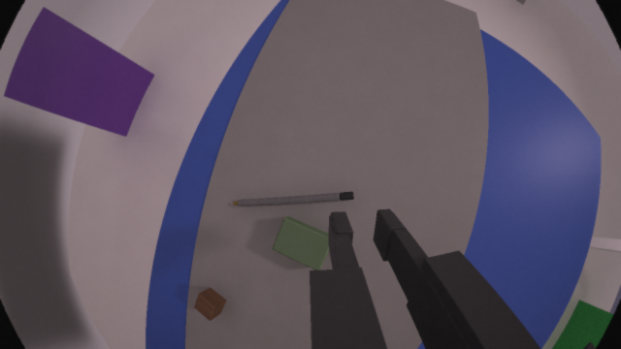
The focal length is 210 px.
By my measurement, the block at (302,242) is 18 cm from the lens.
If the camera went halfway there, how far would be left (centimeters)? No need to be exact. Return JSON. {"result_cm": 9}
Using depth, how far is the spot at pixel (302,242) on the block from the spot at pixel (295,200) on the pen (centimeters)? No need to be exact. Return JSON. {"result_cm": 4}
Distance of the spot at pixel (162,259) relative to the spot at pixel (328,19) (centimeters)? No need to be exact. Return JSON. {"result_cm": 42}
